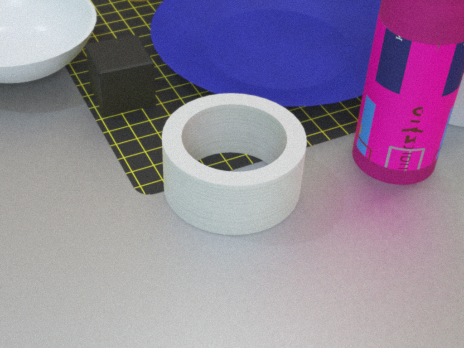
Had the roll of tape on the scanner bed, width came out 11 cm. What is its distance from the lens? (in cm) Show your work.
True span ~ 11.0 cm, as given
Edges: (163, 164), (303, 164)
Span in pixels = 303 - 163 = 140 px
Focal length ~ 720 px
Depth = focal length * true span / span in pixels = 720 * 11.0 / 140 = 56.6 cm
